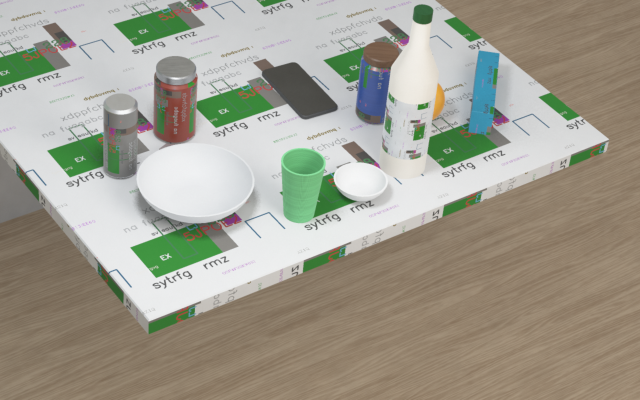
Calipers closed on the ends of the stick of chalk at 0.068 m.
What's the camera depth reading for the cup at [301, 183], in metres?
2.51

